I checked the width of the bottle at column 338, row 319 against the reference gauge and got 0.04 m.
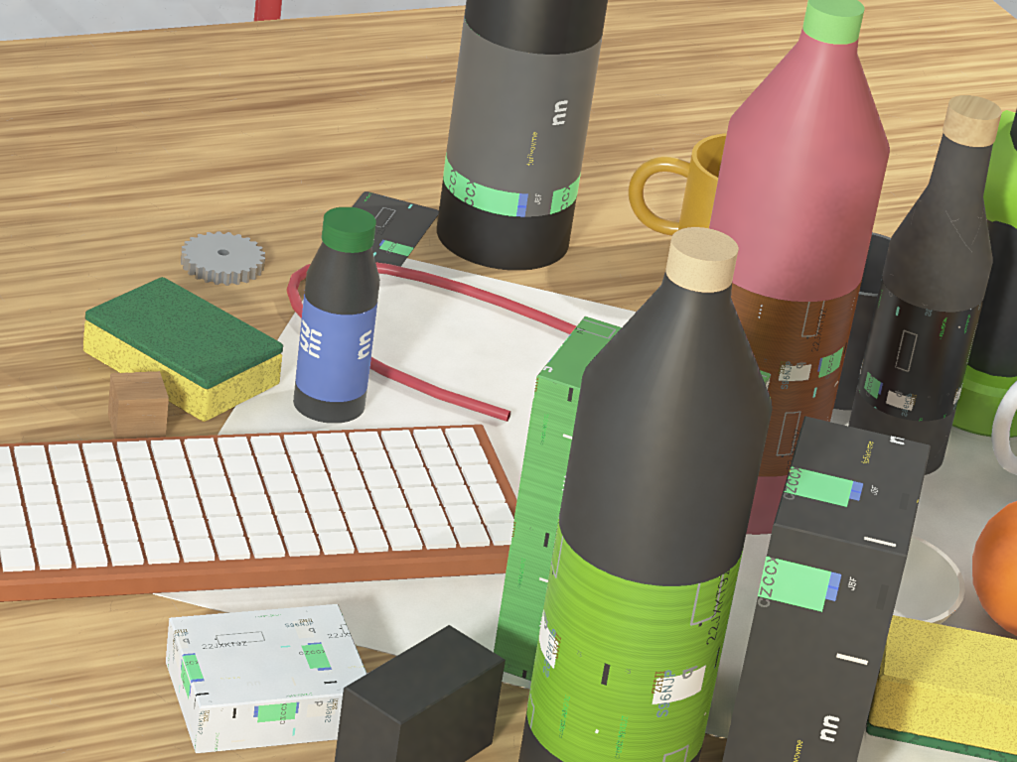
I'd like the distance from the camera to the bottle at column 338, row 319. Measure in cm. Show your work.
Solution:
Physical span = 4.0 cm (your figure)
Opposite edges: (302, 310), (375, 319)
Span in the image = sqrt((375 - 302)**2 + (319 - 310)**2) = 74 px
Focal length ~ 2910 px
Distance = focal length * physical span / span in the image = 2910 * 4.0 / 74 = 157.3 cm
